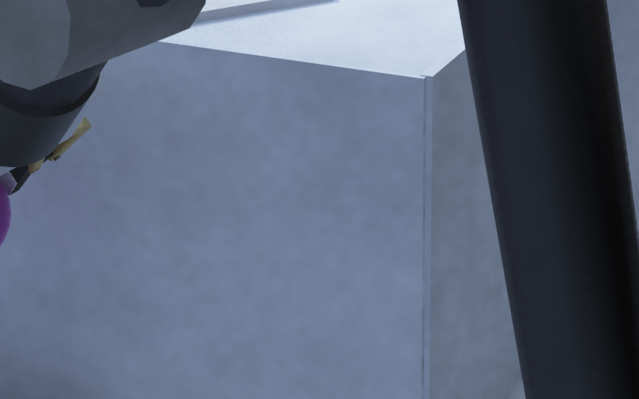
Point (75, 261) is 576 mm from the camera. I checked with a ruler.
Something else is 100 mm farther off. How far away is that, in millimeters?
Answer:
It works out to 676 mm.
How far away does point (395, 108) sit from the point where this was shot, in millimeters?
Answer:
That's 465 mm.
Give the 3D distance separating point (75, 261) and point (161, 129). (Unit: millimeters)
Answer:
Straight line: 93 mm.
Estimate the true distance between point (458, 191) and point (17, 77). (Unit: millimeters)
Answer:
224 mm
